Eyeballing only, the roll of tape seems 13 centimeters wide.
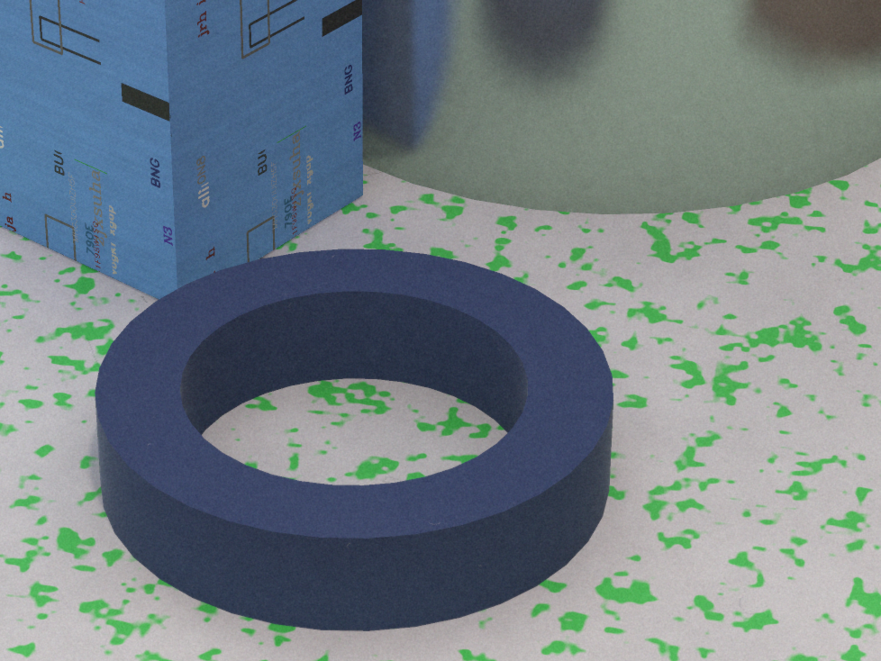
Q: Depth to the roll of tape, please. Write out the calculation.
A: True size ≈ 11.0 cm
Edge pixels: (97, 439), (611, 439)
Apparent size = 611 - 97 = 514 px
Focal length ≈ 3160 px
Distance = focal length · true size / apparent size = 3160 · 11.0 / 514 = 67.6 cm
